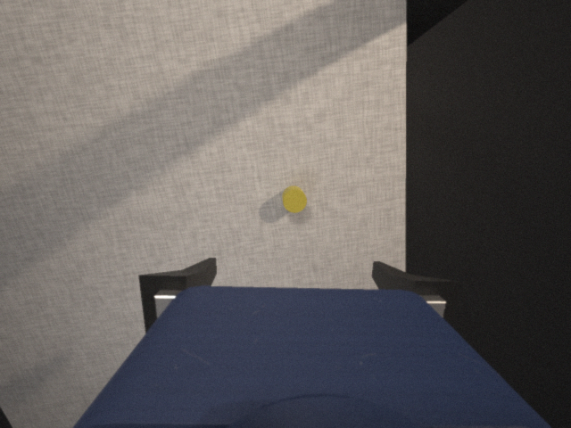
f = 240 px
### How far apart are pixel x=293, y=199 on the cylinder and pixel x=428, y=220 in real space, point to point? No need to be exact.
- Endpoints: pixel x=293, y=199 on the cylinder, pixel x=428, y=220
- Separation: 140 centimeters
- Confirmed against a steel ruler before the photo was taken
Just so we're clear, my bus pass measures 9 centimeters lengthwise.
140 centimeters.

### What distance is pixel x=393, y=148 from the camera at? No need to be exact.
Around 51 centimeters.

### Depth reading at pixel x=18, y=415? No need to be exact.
Around 64 centimeters.

